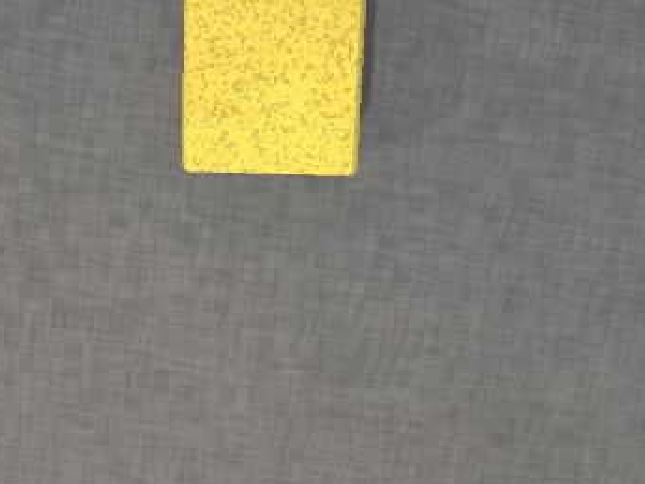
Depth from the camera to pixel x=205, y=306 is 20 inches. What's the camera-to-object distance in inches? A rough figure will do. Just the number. 20
